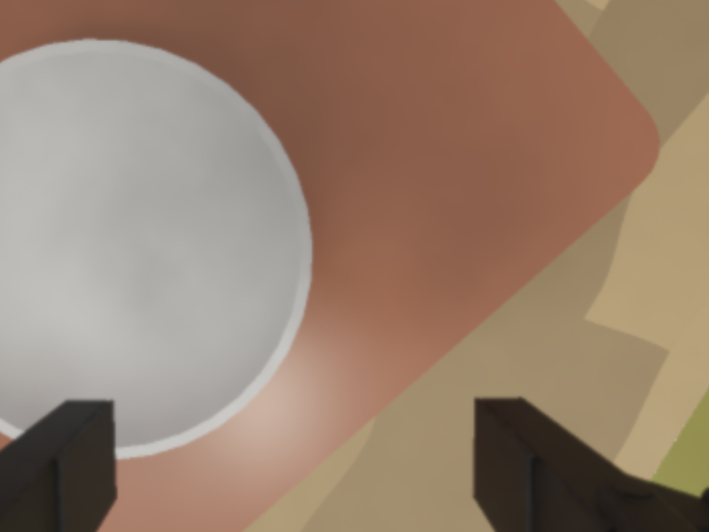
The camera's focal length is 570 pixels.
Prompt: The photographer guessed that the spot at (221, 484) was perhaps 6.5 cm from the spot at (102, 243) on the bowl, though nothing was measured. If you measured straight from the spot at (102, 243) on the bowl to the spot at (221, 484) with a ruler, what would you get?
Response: Between the spot at (102, 243) on the bowl and the spot at (221, 484), the distance is 8.5 cm.

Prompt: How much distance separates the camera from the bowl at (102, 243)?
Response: The bowl at (102, 243) sits 16.5 cm from the camera.

